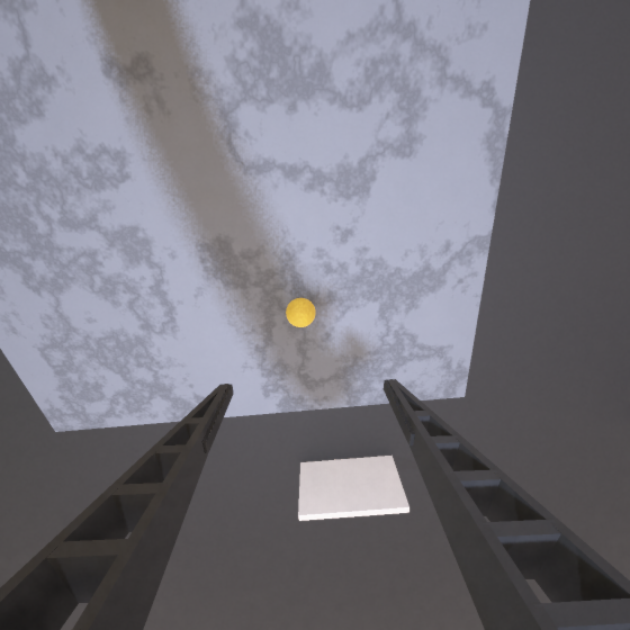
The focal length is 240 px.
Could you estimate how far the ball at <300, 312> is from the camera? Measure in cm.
~33.1 centimetres.
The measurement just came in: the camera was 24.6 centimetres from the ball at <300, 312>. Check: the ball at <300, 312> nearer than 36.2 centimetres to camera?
Yes.
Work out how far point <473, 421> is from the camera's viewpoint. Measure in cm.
~116.3 centimetres.
